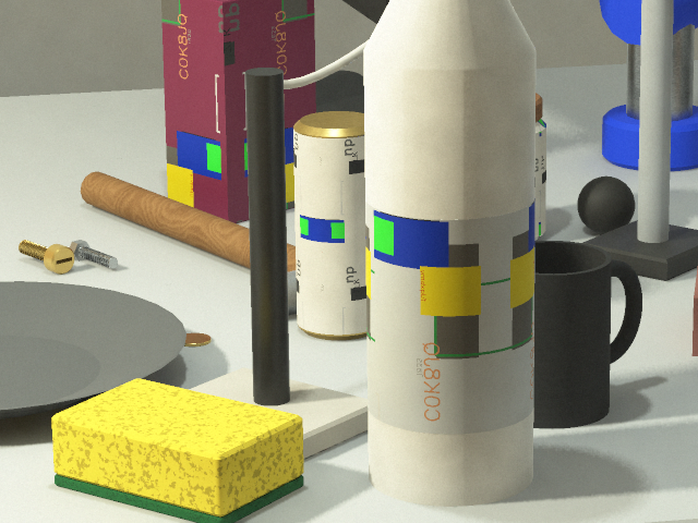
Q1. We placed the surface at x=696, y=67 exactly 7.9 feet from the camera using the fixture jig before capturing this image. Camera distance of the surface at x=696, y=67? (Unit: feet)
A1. 7.9 feet

